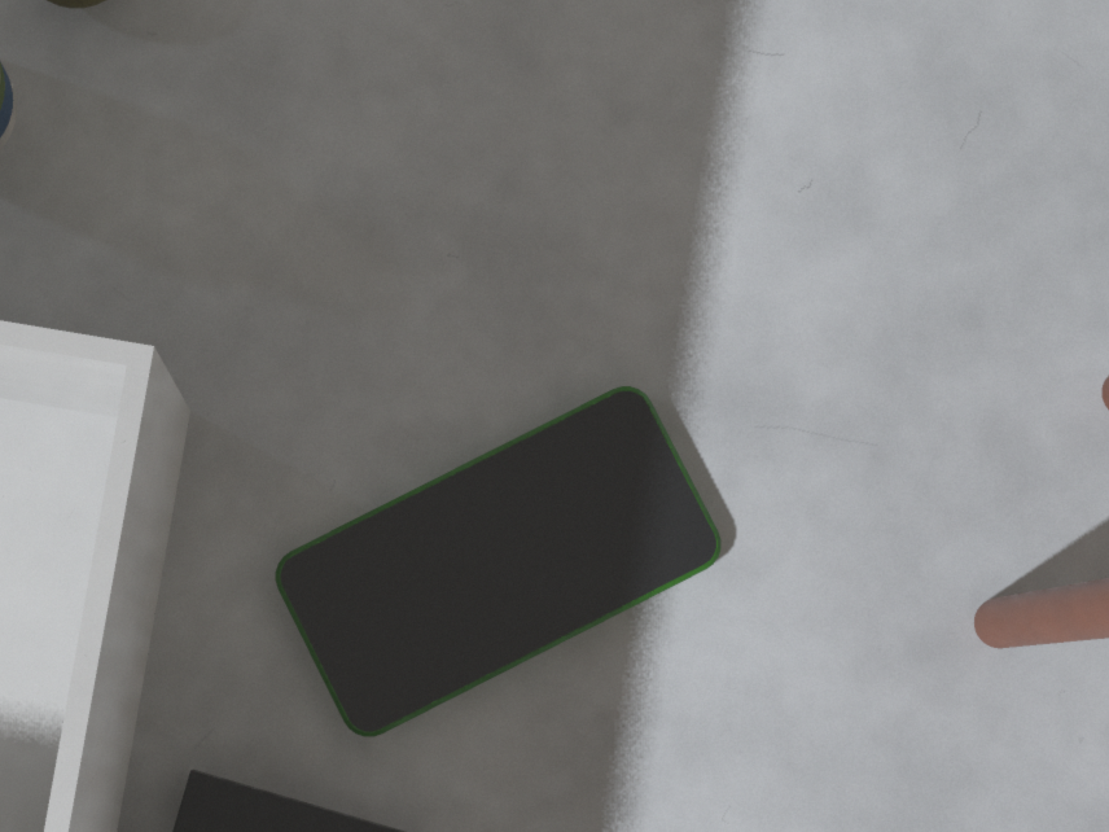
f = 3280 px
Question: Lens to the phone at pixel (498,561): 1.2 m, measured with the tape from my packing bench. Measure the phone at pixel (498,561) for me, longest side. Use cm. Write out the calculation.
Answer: Distance from the camera ≈ 120.0 cm (given)
Edge pixels: (311, 655), (684, 466)
Apparent size = √((684 - 311)² + (655 - 466)²) = 418 px
Actual size = distance from the camera · apparent size / focal length = 120.0 · 418 / 3280 = 15.3 cm
